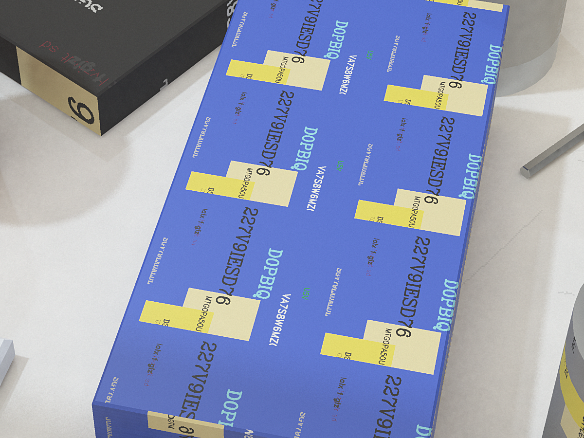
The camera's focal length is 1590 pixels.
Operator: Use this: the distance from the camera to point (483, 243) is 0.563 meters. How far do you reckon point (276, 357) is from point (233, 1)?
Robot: 0.209 meters
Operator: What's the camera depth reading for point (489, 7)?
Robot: 0.558 meters
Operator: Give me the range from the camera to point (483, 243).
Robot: 0.563 meters
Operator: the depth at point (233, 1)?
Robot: 0.62 meters
